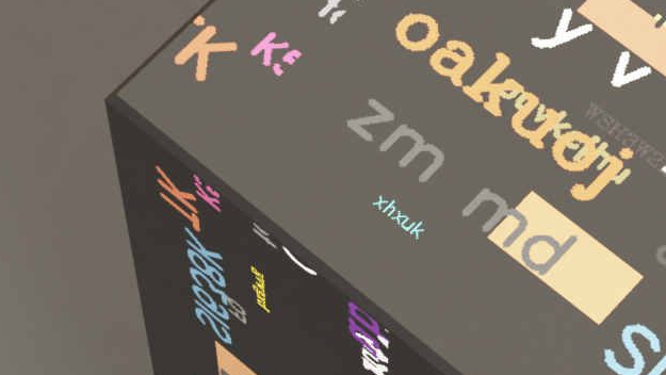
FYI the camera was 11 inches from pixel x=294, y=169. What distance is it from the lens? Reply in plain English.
Along the camera's viewing axis, pixel x=294, y=169 is 11 inches out.
